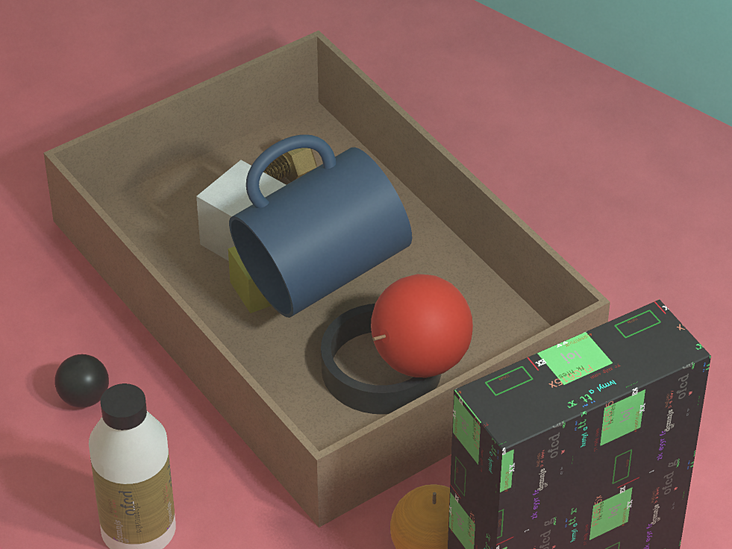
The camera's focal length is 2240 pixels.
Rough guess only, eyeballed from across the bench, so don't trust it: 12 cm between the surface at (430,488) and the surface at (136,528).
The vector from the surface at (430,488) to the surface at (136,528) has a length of 20 cm.
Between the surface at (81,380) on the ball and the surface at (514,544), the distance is 38 cm.
